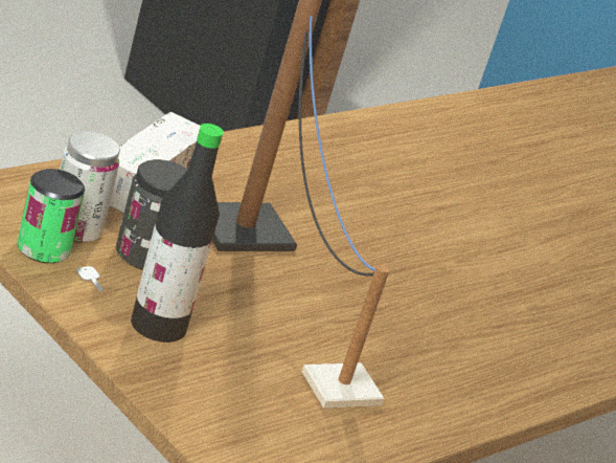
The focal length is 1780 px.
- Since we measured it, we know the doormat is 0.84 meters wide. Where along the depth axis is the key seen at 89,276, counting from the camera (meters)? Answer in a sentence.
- The camera depth at the key seen at 89,276 is 2.39 meters.
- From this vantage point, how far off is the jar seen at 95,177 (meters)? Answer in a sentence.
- The jar seen at 95,177 is at a depth of 2.4 meters.
